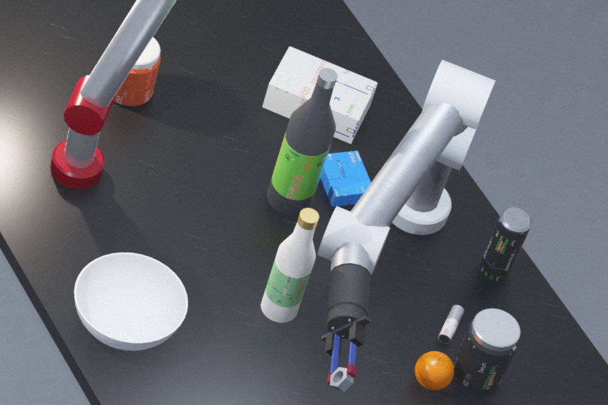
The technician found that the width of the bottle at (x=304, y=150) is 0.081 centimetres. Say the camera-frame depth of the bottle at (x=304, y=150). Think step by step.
0.081 centimetres can't be right, so I'll go by the picture.
Real size ≈ 7.4 cm
Edge pixels: (285, 134), (329, 148)
Size in the image = √((329 − 285)² + (148 − 134)²) = 46 px
Focal length ≈ 2420 px
Distance = focal length × real size ÷ size in the image = 2420 × 7.4 ÷ 46 = 389.3 cm
